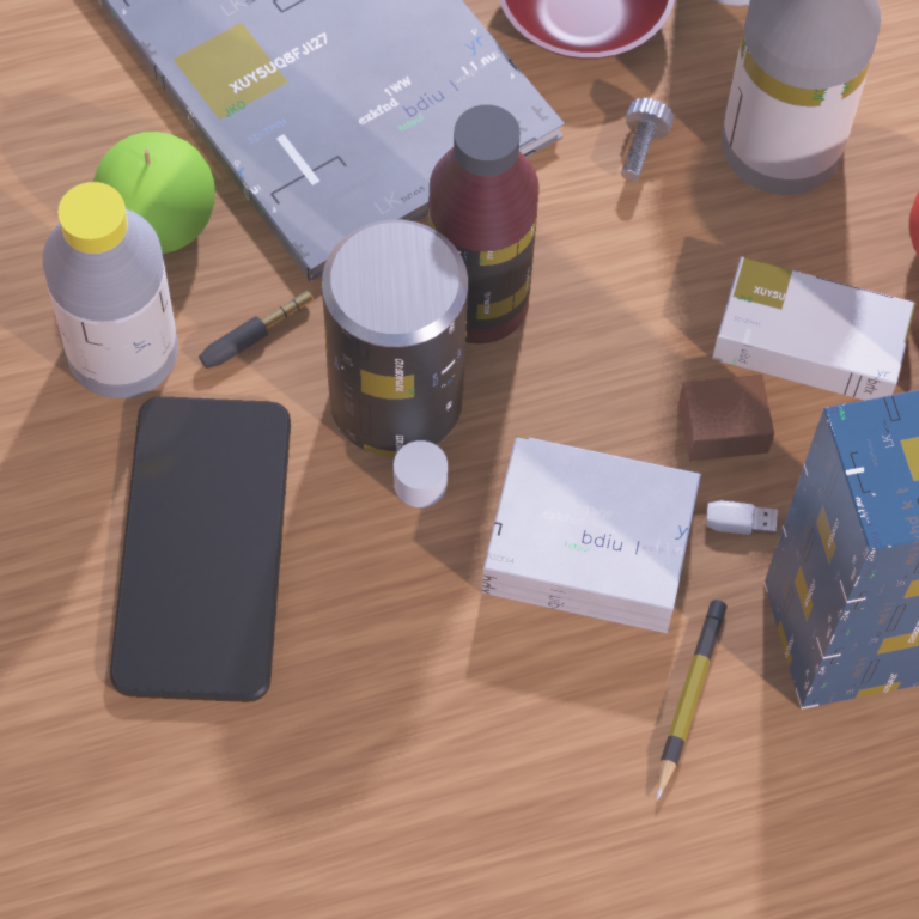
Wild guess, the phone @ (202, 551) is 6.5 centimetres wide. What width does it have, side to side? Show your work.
Distance from the camera ~ 115.3 cm
Edges: (123, 543), (280, 555)
Span in pixels = sqrt((280 - 123)**2 + (555 - 543)**2) = 157 px
Focal length ~ 2420 px
Real span = distance from the camera * span in pixels / focal length = 115.3 * 157 / 2420 = 7.5 cm
